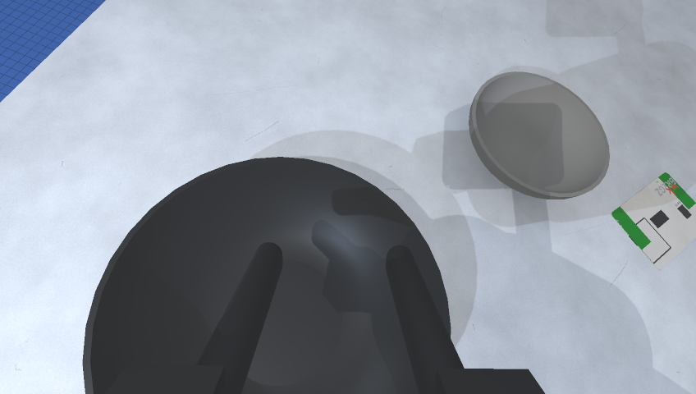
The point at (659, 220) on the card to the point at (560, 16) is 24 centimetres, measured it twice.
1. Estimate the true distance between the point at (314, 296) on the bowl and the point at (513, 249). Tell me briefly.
I get 15.4 centimetres.
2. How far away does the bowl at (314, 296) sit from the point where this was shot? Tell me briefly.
22.8 centimetres.
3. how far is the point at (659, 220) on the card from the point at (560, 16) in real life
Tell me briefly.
It comes to 24 centimetres.
